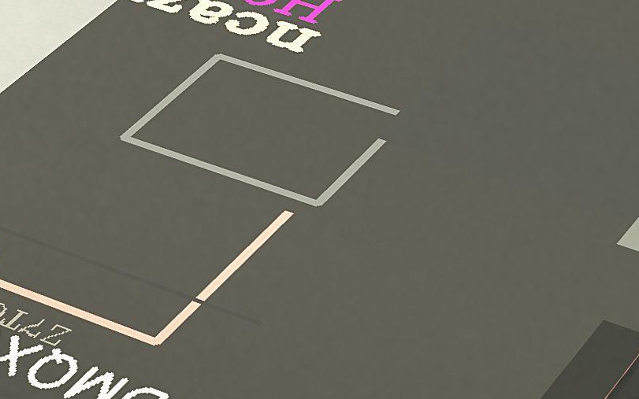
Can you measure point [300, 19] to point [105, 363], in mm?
113
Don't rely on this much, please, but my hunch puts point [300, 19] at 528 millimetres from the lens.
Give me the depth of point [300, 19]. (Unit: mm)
508
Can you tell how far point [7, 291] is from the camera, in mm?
437
